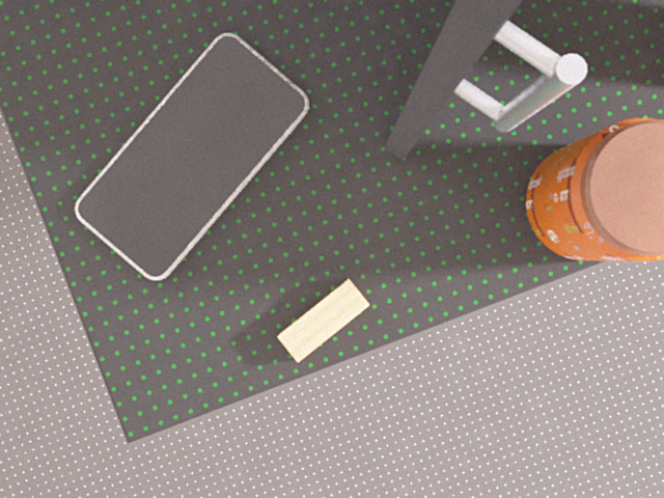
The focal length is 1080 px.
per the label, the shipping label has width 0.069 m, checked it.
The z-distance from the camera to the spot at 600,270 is 1.574 m.
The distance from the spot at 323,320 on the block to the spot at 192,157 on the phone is 0.13 m.
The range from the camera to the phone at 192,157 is 0.669 m.
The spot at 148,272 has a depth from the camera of 0.669 m.
